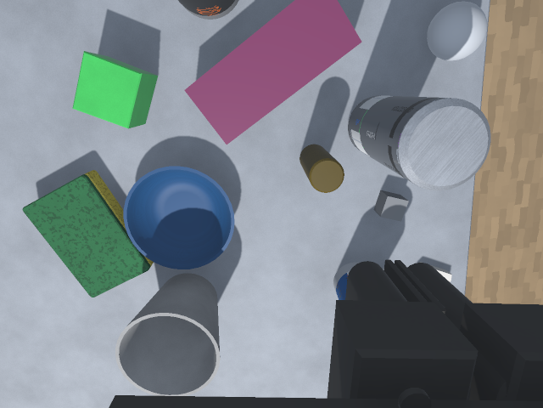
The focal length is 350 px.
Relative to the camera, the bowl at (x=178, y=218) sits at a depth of 34 cm.
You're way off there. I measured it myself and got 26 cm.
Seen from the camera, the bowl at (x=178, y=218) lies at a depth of 26 cm.
